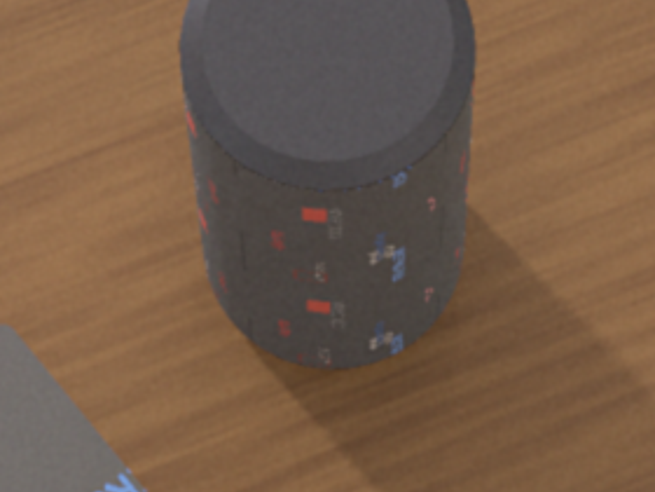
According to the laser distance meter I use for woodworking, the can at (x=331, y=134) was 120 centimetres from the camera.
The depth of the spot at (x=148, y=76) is 140 centimetres.
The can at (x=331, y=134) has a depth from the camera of 120 centimetres.
